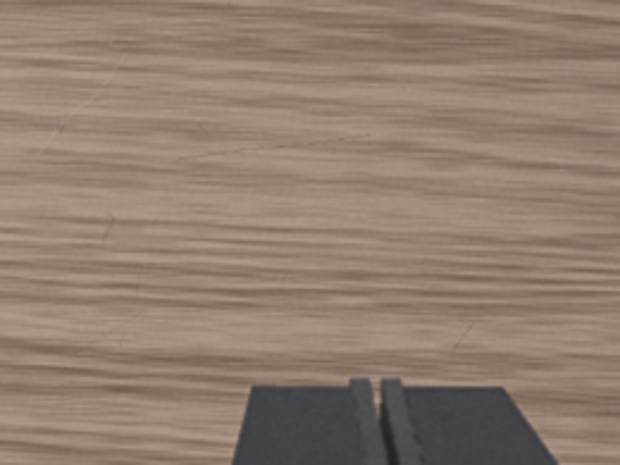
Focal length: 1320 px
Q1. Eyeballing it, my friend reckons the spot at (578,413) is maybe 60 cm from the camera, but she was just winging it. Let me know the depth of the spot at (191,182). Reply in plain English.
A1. The distance from the camera to the spot at (191,182) is 36.2 cm.

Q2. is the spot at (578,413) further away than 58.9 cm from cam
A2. nope

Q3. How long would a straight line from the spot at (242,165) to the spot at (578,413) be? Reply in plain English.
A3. The distance from the spot at (242,165) to the spot at (578,413) is 12.2 cm.

